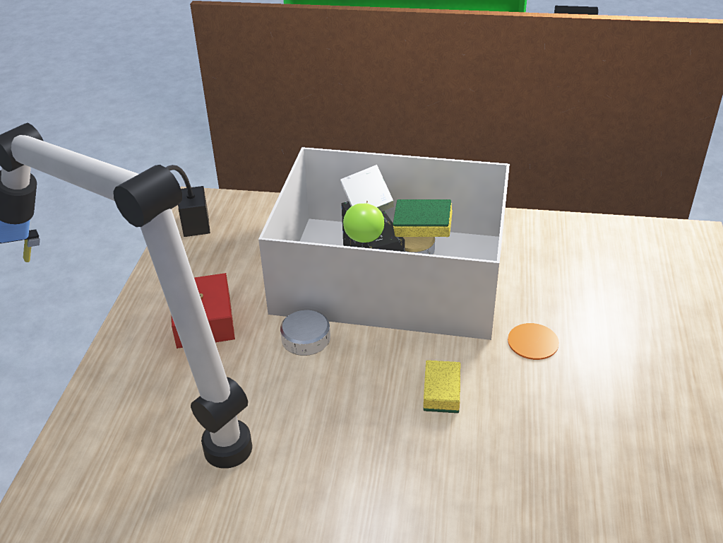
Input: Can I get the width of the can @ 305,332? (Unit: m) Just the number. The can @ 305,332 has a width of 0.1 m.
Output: 0.1
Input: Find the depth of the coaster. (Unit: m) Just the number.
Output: 1.7
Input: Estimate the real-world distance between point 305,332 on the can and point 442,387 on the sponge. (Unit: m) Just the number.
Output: 0.3
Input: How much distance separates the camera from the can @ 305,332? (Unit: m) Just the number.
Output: 1.68
